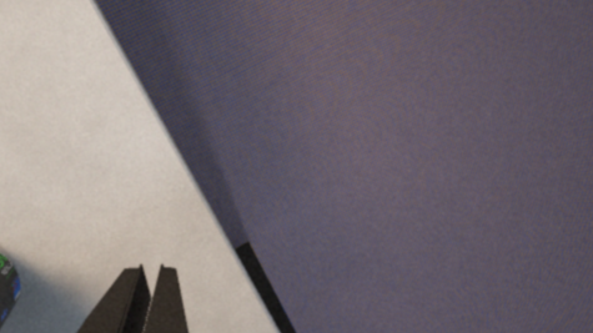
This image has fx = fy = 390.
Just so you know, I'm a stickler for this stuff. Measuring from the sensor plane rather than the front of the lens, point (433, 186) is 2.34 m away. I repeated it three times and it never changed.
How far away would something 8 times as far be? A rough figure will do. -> 18.72 m
